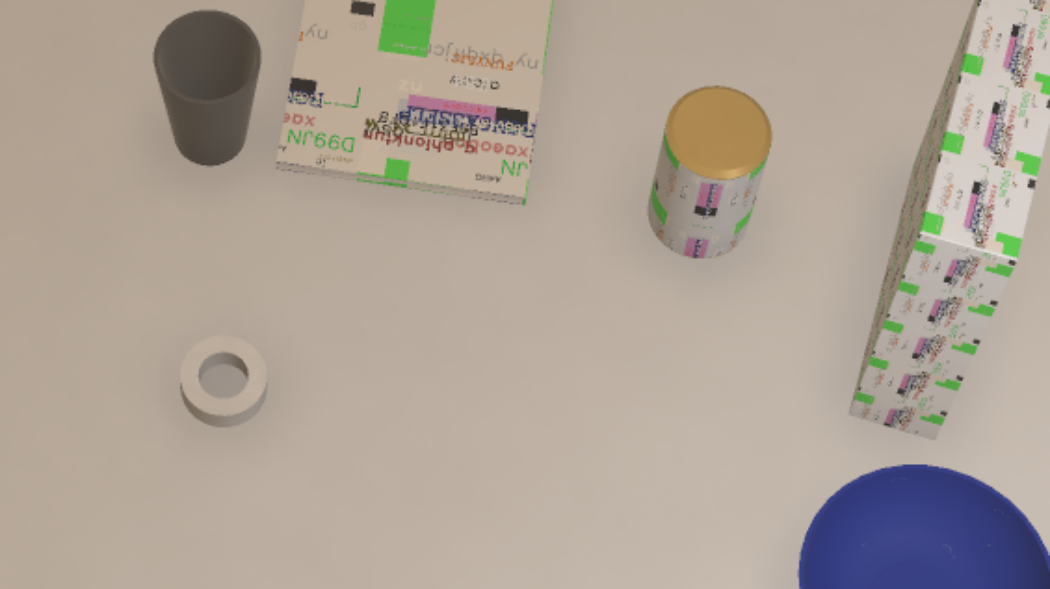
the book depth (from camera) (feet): 7.2
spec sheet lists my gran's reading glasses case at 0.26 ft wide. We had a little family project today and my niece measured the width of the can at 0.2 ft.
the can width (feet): 0.2
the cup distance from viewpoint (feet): 6.7
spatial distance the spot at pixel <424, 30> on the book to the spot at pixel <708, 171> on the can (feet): 0.8
